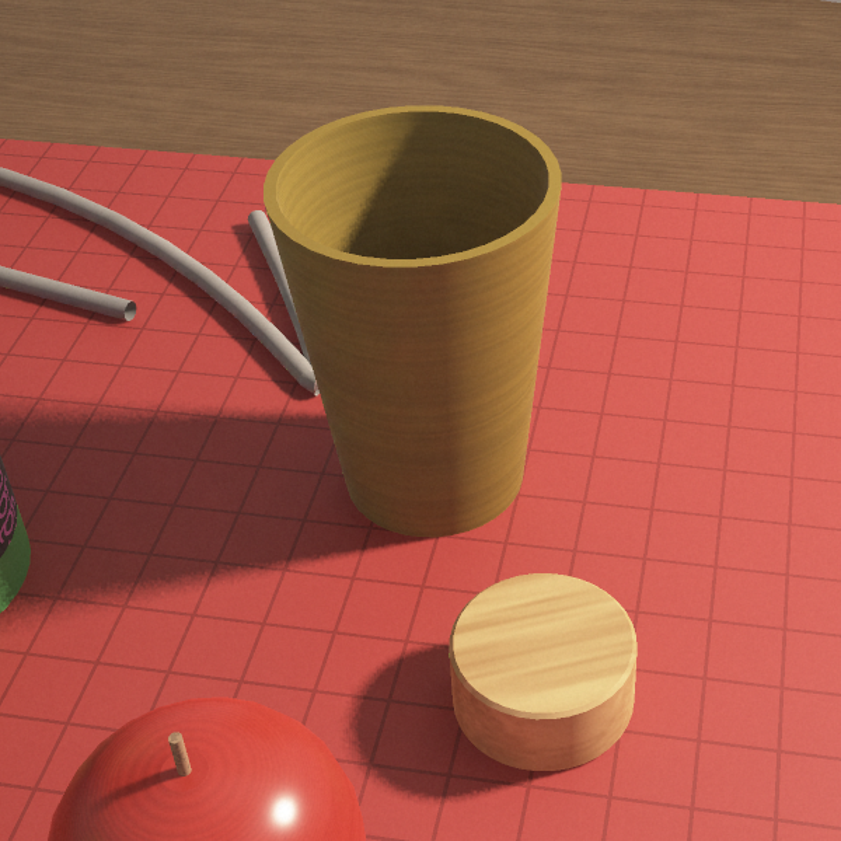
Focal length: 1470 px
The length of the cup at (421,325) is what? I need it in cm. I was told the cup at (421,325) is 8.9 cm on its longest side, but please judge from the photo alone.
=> 11.1 cm
